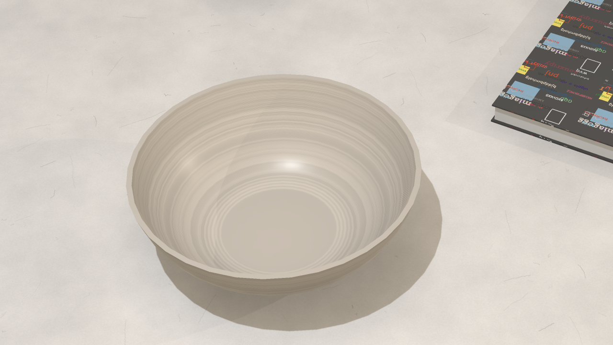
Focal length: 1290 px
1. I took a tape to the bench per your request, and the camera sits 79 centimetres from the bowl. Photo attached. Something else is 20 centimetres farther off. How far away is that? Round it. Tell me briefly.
That would be 99 centimetres.
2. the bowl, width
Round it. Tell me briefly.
The bowl measures 16 centimetres across.
